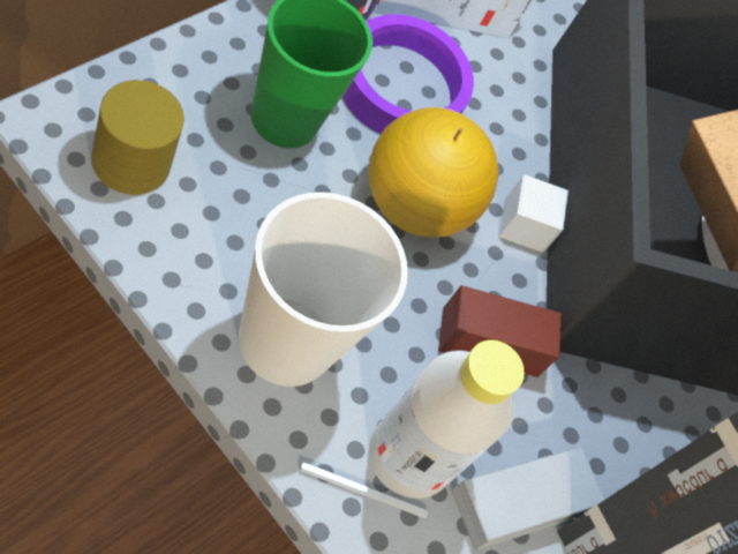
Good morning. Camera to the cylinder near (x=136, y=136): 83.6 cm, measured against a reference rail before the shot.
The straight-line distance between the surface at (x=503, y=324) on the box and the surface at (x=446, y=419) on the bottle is 16.1 cm.
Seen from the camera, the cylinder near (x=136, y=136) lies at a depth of 83.6 cm.
